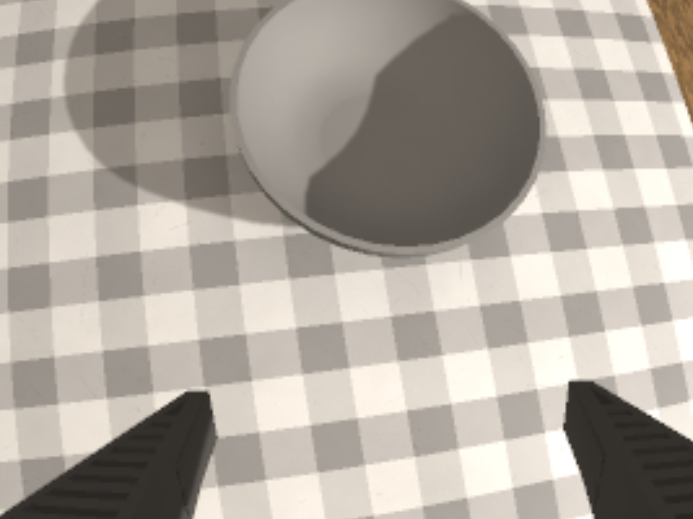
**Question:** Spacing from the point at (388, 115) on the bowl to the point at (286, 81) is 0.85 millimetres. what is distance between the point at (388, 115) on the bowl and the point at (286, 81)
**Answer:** That 0.85 millimetres doesn't fit this picture. I'd estimate 50 millimetres.

